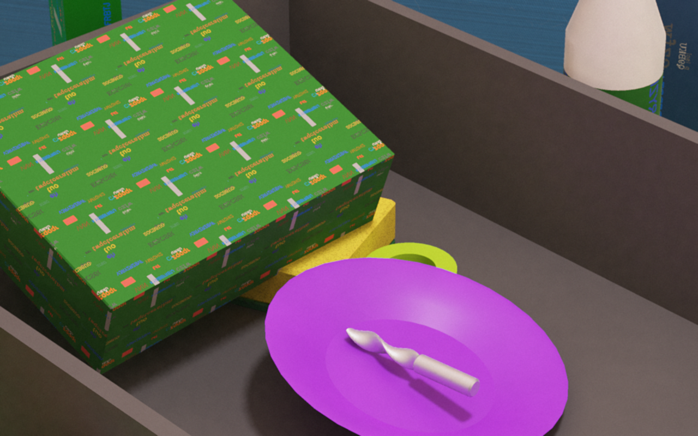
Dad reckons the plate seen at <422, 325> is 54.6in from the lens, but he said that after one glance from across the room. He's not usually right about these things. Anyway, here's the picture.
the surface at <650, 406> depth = 44.6in
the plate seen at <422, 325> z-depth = 46.1in
